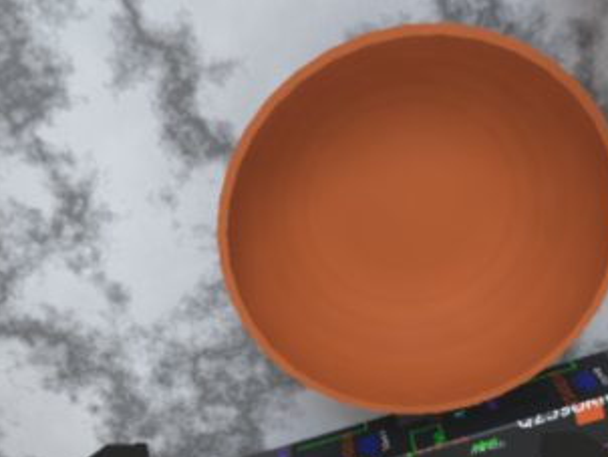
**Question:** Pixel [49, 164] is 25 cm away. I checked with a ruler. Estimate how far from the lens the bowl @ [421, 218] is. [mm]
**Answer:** 251 millimetres from the camera.

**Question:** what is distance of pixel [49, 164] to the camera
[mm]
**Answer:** It's 250 millimetres.

